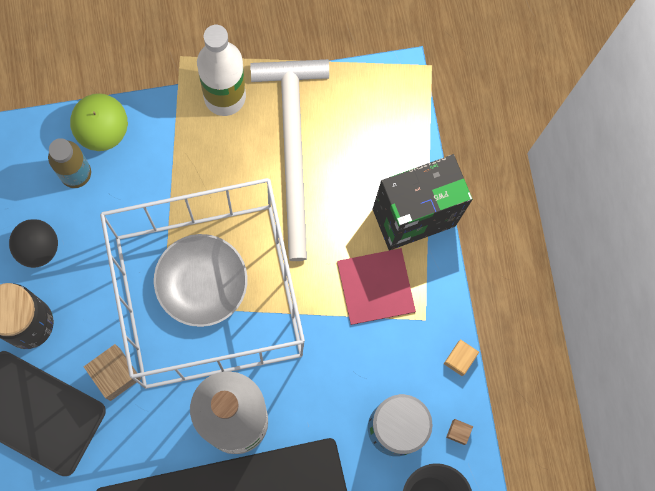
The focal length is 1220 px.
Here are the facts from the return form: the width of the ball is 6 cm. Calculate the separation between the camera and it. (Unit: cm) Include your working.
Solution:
Physical span ≈ 6.0 cm (from the question)
Edges: (16, 260), (50, 226)
Span in the image = √((50 - 16)² + (260 - 226)²) = 48 px
Distance = focal length × physical span / span in the image = 1220 × 6.0 / 48 = 152.5 cm
